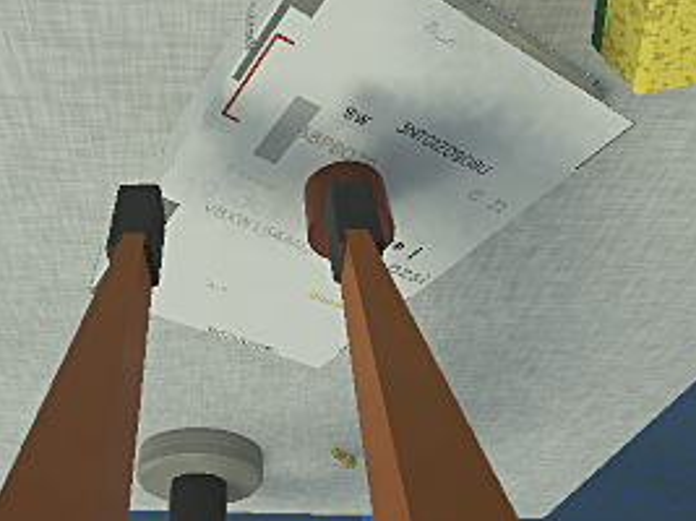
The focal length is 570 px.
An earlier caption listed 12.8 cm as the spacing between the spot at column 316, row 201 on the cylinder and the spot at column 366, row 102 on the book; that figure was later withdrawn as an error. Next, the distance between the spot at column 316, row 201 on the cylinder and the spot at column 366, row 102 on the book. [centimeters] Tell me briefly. Estimated: 3.5 cm.
